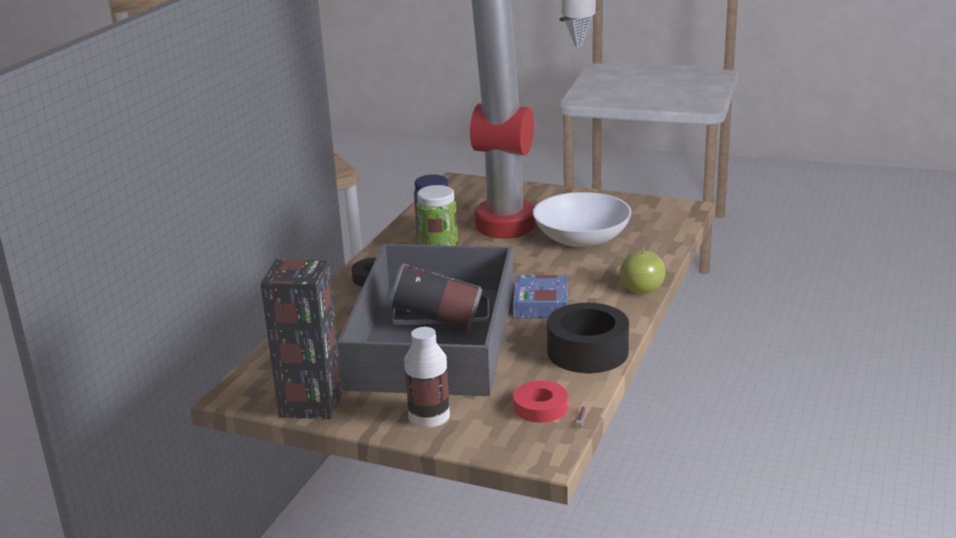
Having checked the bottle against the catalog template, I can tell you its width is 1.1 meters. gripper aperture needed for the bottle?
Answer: I think there's been a mix-up: it looks like 0.05 meters, not 1.1 meters.
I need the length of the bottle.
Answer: approximately 0.13 meters
